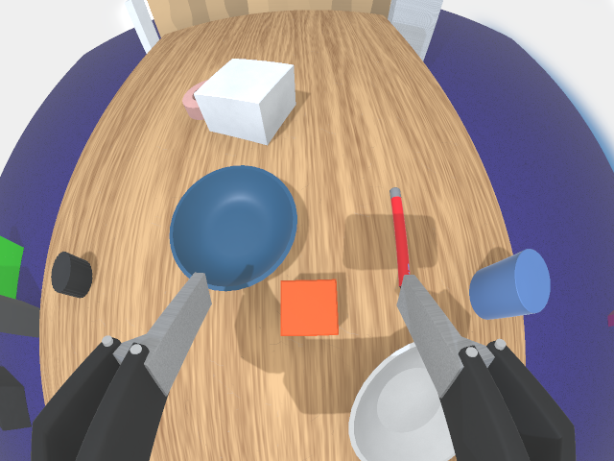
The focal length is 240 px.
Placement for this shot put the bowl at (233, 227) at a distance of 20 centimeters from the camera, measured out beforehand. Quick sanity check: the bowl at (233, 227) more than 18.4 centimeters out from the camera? Yes
